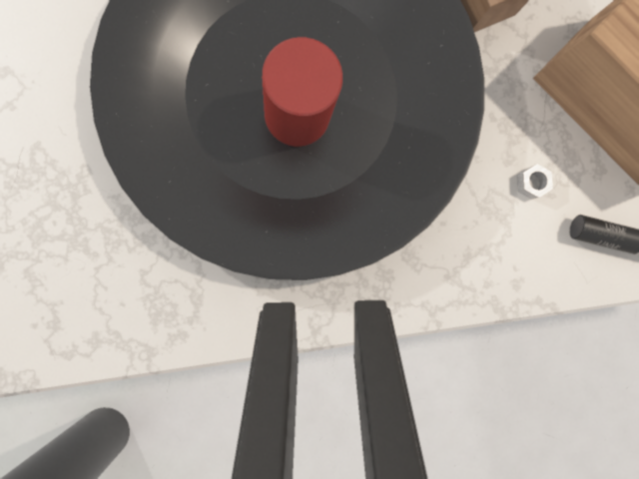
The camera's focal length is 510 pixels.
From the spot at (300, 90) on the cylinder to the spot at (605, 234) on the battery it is 183 mm.
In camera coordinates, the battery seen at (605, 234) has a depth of 275 mm.
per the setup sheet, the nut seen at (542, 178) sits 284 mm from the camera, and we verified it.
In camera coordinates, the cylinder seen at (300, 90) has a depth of 220 mm.
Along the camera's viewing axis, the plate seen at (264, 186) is 270 mm out.
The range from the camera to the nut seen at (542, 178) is 284 mm.
